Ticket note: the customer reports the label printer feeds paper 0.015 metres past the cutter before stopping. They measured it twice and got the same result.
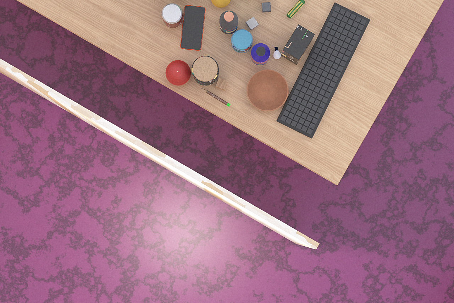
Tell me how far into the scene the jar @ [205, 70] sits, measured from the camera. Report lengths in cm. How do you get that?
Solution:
True span: about 8.6 cm
Endpoints: (191, 70), (218, 70)
Span in the image = 218 - 191 = 27 px
Focal length: about 1630 px
Depth = focal length * true span / span in the image = 1630 * 8.6 / 27 = 519.2 cm
